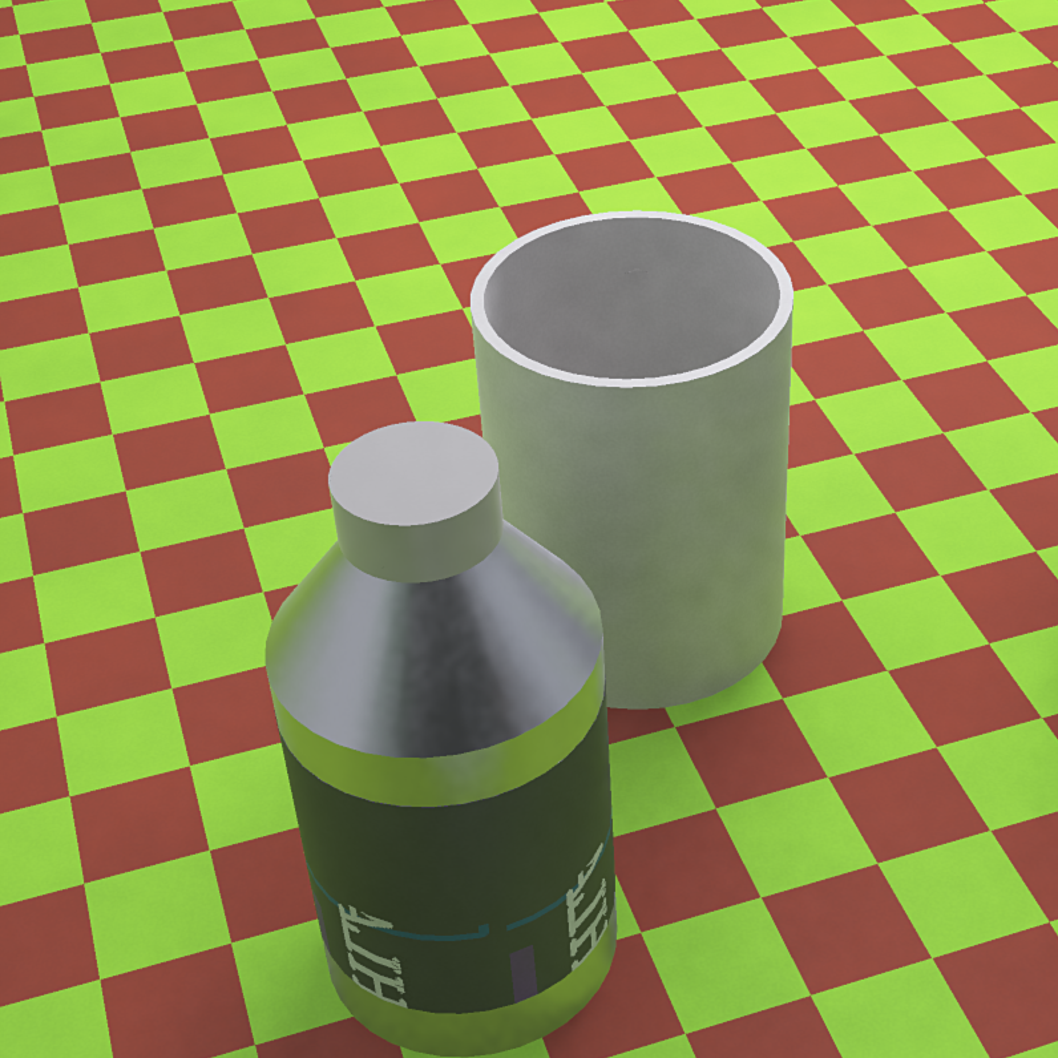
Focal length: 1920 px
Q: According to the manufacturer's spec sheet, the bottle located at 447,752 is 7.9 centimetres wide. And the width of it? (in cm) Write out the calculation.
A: Actual span ≈ 7.9 cm (given)
So the width is 7.9 cm.
